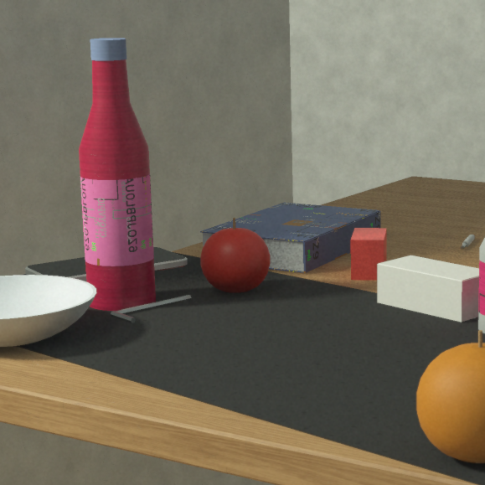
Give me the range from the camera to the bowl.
The bowl sits about 44.8 in away.

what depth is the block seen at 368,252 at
About 49.5 in from the camera.

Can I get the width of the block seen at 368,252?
Just about 1.3 in.

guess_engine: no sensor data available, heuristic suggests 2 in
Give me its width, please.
Approximately 1.3 in.

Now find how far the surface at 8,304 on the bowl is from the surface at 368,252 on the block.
Straight line: 13.2 in.

